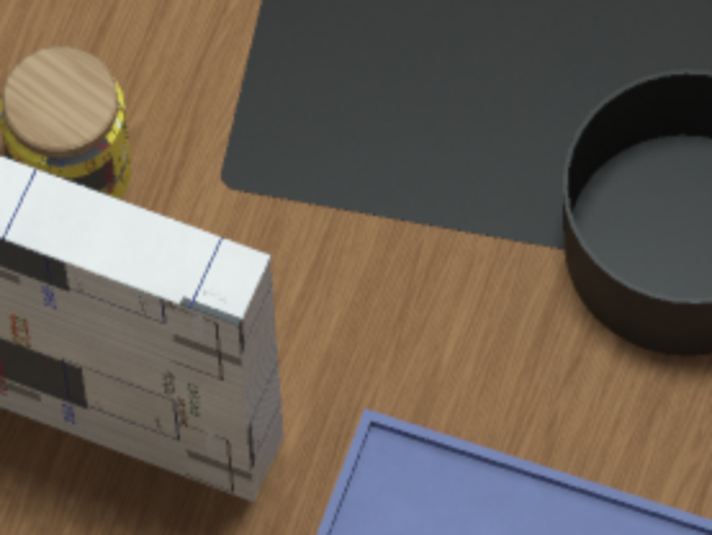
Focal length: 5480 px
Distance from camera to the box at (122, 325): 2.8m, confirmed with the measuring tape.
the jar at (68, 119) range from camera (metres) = 2.95
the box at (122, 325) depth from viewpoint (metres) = 2.8
